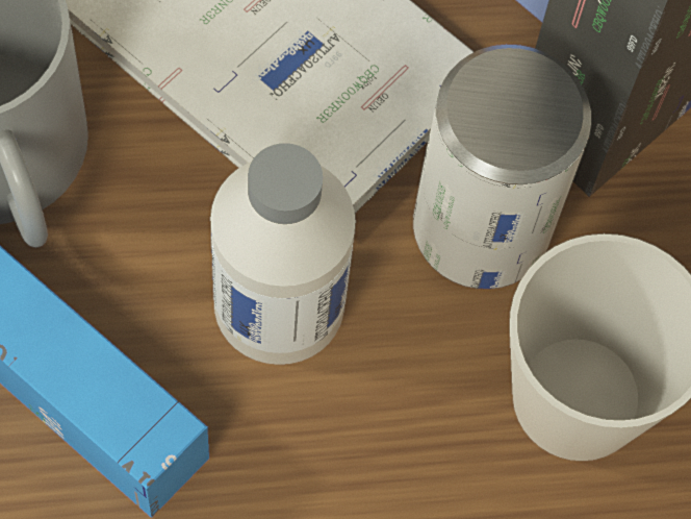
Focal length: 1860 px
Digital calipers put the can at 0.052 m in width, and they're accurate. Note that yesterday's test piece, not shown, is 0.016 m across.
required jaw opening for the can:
0.052 m
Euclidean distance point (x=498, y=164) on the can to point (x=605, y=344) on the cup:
0.112 m
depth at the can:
0.632 m
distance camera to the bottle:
0.625 m
